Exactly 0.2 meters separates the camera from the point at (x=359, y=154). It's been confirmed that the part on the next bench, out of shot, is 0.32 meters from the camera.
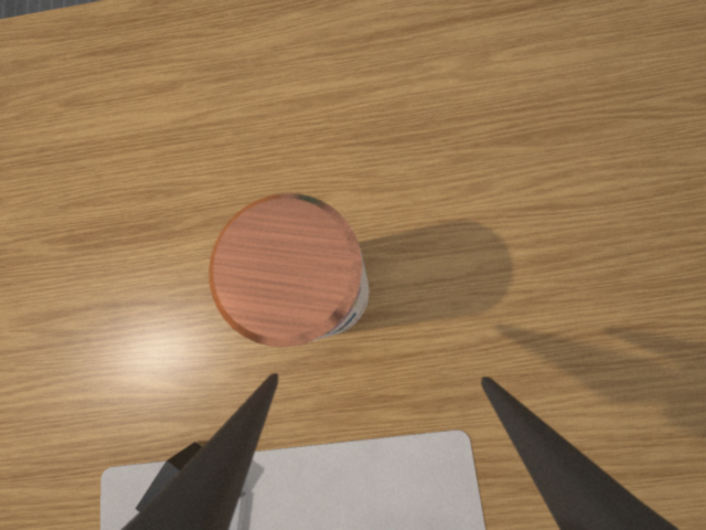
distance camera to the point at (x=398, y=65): 0.208 meters
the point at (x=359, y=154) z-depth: 0.2 meters
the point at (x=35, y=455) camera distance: 0.183 meters
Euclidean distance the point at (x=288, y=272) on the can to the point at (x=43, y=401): 0.198 meters
